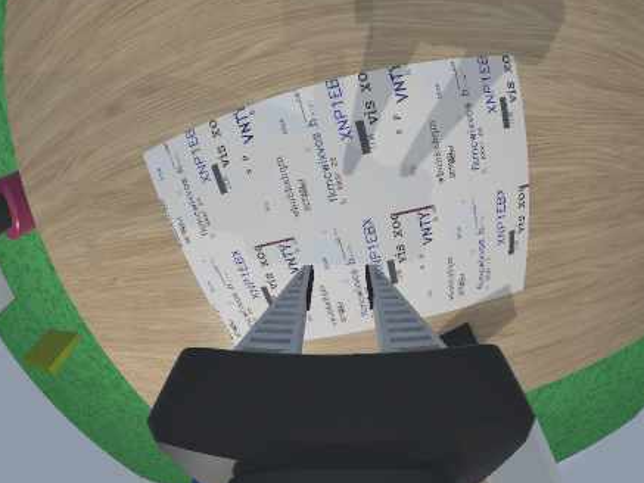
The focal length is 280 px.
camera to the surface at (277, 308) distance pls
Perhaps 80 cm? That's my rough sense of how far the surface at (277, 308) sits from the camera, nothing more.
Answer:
Around 13.2 cm.
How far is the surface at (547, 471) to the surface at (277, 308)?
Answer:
The distance is about 202.7 cm.
